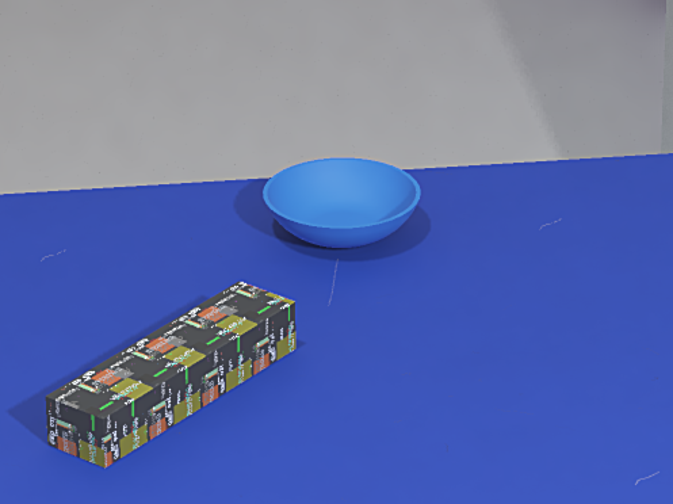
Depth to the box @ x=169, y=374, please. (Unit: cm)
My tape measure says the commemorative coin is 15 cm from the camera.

228 cm

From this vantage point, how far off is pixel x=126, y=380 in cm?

228 cm

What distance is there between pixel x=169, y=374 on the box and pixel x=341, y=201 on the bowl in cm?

31 cm

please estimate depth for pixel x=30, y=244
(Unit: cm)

251 cm

